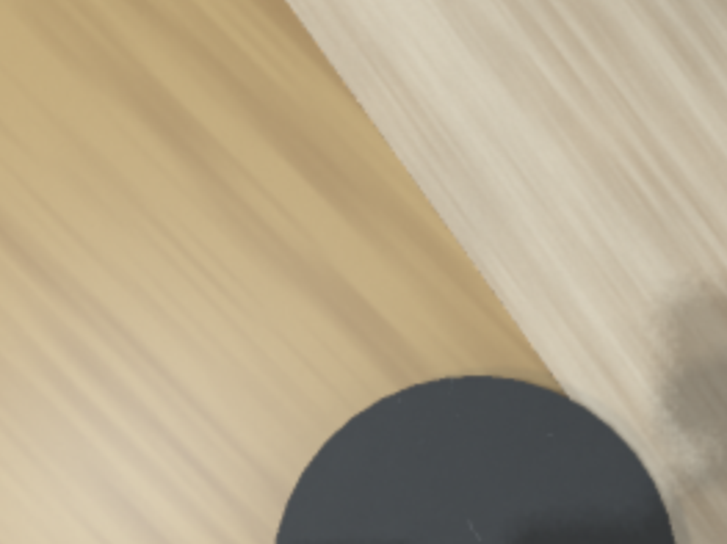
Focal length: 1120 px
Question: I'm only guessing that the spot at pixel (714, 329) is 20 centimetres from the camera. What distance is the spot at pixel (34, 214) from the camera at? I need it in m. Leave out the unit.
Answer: 0.258

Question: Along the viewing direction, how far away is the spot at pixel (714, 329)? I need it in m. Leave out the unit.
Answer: 0.245

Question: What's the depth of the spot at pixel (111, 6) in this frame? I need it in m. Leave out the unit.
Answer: 0.265

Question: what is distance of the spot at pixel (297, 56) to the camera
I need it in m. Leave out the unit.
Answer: 0.261

